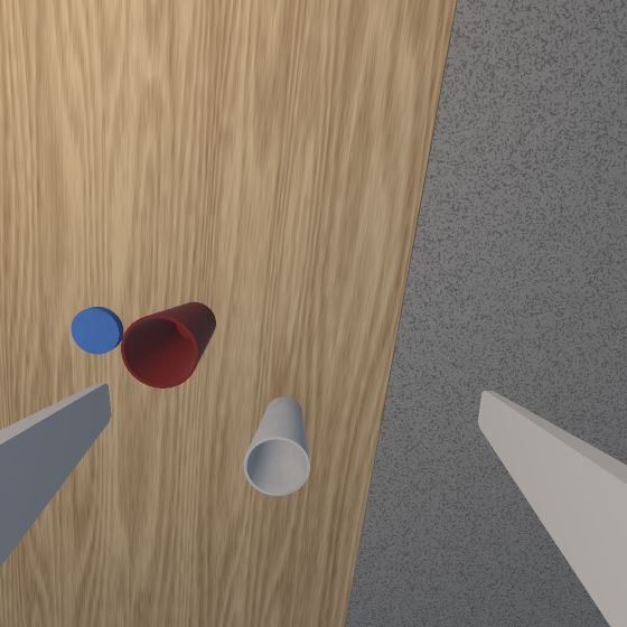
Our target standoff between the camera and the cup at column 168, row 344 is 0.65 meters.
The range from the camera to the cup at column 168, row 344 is 0.43 meters.
